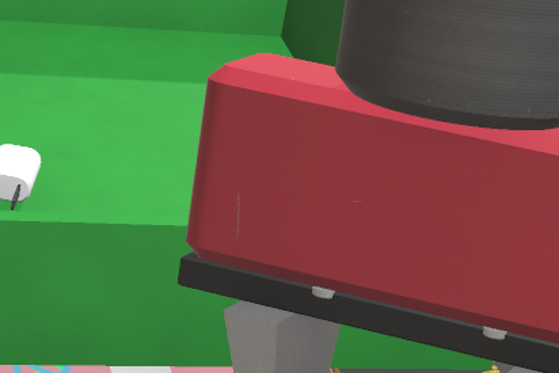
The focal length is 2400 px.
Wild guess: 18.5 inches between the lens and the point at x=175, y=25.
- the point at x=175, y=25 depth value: 58.5 inches
